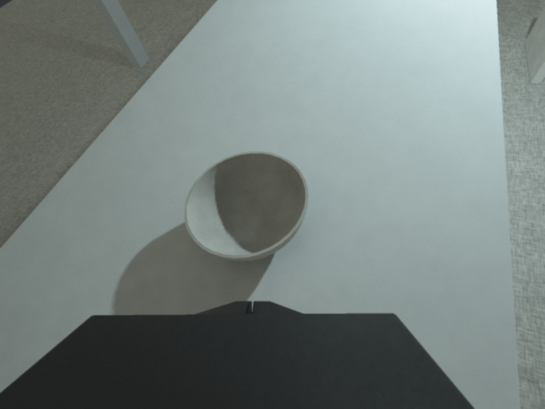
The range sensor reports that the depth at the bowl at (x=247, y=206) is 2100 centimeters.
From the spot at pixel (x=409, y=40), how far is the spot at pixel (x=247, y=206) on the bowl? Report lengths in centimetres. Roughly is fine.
about 42 centimeters
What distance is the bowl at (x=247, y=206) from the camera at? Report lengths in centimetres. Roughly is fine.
Roughly 36 centimeters. The 2100 centimeters figure must have the wrong number or unit.
